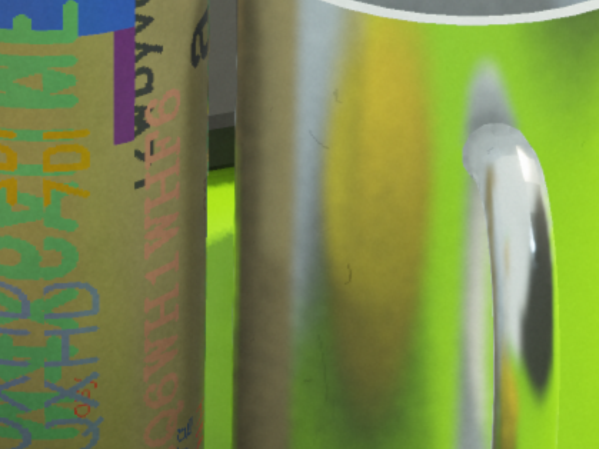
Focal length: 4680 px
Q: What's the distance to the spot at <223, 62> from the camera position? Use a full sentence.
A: The spot at <223, 62> sits 91.9 centimeters from the camera.
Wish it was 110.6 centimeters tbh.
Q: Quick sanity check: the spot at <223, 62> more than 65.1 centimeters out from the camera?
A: yep
